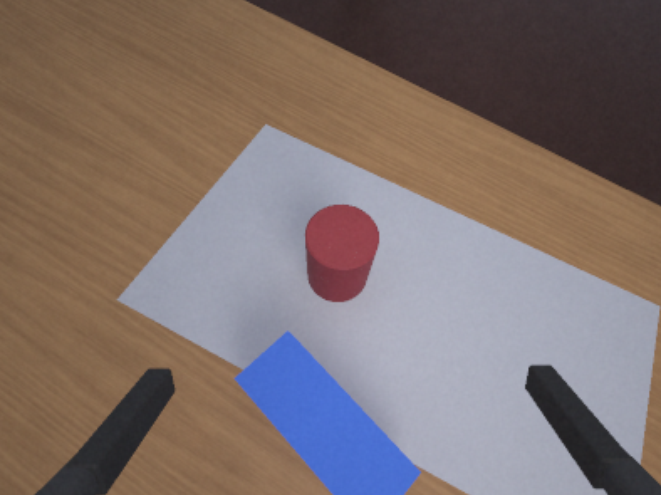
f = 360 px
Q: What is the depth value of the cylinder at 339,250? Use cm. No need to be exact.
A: 25 cm
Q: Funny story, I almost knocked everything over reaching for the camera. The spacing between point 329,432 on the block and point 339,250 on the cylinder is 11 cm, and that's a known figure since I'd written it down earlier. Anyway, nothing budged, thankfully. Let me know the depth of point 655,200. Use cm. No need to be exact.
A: 123 cm
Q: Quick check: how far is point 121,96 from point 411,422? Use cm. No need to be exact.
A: 41 cm
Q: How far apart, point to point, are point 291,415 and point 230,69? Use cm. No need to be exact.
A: 36 cm
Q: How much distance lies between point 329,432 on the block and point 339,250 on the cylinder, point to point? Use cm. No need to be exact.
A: 11 cm
